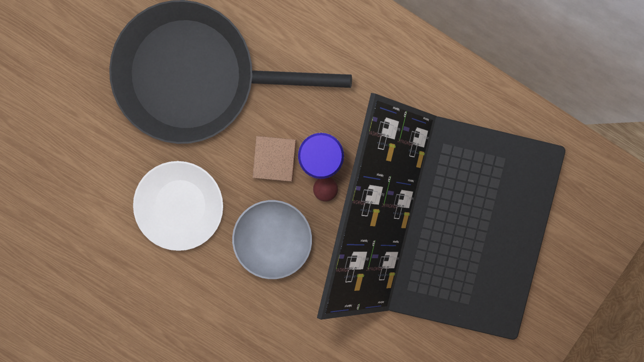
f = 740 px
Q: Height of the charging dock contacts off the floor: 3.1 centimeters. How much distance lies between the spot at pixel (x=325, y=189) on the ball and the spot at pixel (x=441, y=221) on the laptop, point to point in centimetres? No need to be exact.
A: Taking depth into account, the spot at pixel (x=325, y=189) on the ball and the spot at pixel (x=441, y=221) on the laptop are 21 centimeters apart.
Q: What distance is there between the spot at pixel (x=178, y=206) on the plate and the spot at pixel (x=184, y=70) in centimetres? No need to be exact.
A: A straight line from the spot at pixel (x=178, y=206) on the plate to the spot at pixel (x=184, y=70) would be 24 centimeters long.
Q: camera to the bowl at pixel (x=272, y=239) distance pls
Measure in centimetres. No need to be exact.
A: The bowl at pixel (x=272, y=239) sits 130 centimeters from the camera.
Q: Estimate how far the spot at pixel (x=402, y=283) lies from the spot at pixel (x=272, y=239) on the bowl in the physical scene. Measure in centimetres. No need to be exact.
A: Straight-line distance, the spot at pixel (x=272, y=239) on the bowl to the spot at pixel (x=402, y=283): 24 centimeters.
